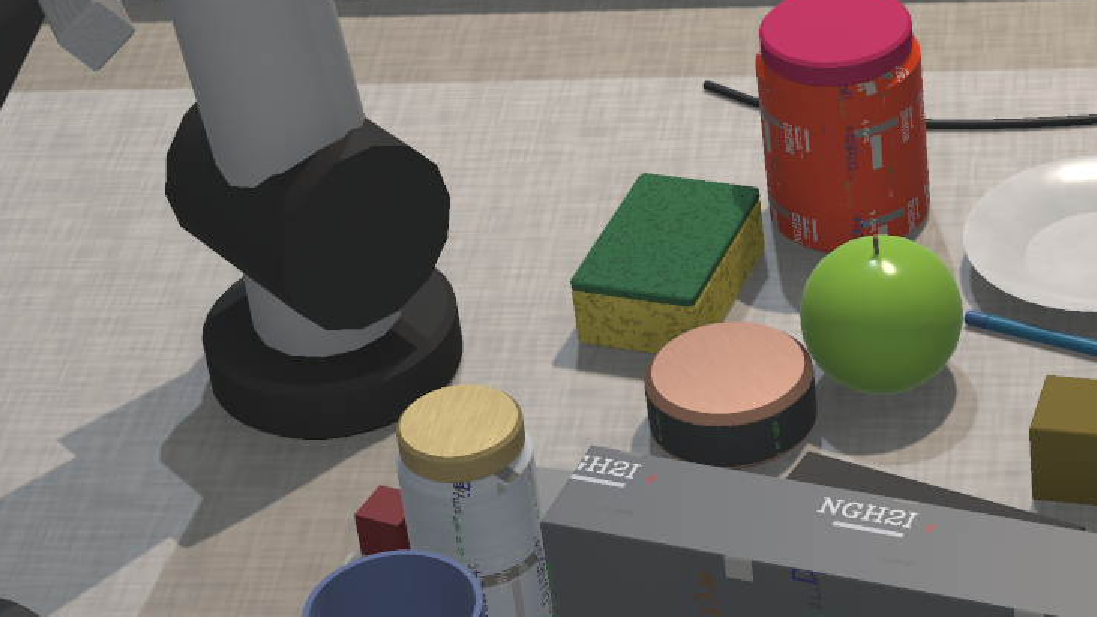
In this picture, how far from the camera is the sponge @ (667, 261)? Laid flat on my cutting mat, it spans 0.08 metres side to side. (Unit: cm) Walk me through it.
Real span = 8.0 cm (given)
Opposite edges: (606, 226), (731, 304)
Apparent span = √((731 - 606)² + (304 - 226)²) = 147 px
Focal length ≈ 3630 px
Depth = focal length · real span / apparent span = 3630 · 8.0 / 147 = 197.6 cm
